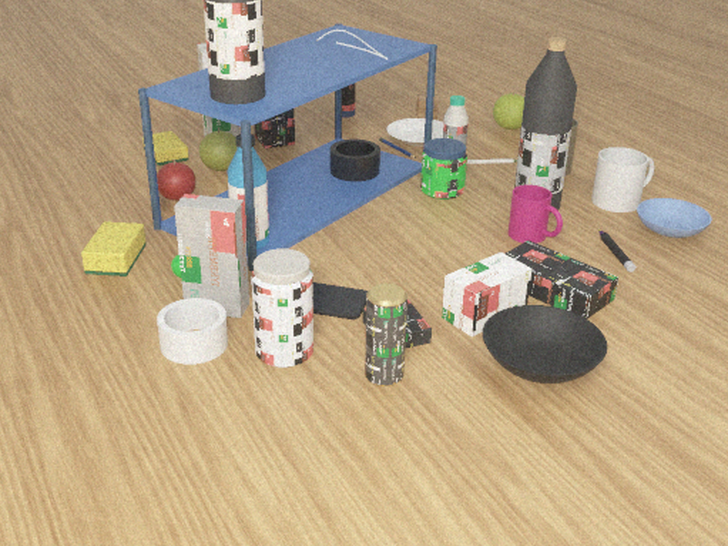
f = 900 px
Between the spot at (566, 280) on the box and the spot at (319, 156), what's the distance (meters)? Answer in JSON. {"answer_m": 0.67}
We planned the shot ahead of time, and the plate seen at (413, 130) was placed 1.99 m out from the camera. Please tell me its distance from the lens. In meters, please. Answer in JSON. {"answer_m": 1.99}
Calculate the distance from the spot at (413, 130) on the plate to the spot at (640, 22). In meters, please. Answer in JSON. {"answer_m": 1.23}
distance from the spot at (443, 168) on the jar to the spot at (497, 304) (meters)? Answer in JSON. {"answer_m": 0.42}
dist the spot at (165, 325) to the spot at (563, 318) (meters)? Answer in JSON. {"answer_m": 0.56}
